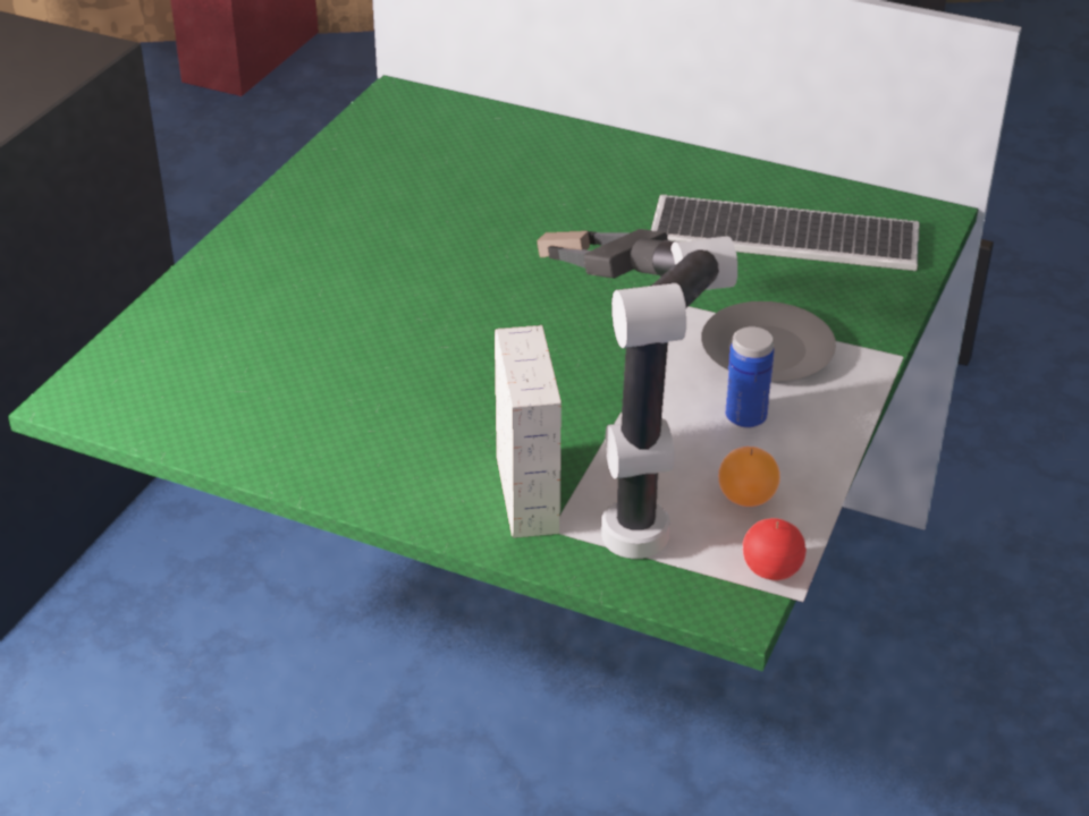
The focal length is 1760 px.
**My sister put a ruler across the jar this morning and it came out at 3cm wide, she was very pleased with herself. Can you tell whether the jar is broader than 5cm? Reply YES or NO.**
NO

